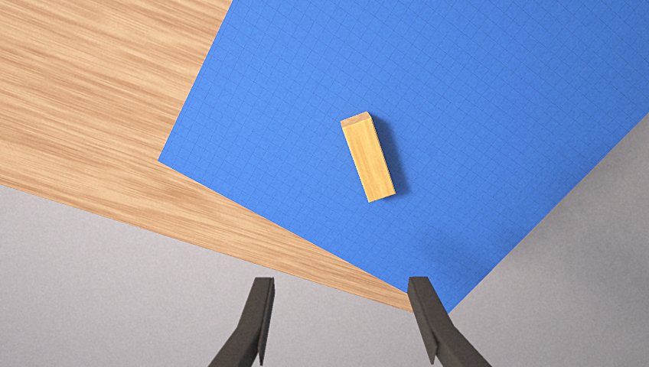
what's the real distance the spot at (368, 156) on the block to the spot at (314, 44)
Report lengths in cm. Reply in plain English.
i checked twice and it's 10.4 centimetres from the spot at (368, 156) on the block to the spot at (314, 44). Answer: I get 10.4 centimetres.
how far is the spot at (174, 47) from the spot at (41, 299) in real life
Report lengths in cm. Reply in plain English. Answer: I get 133 centimetres.
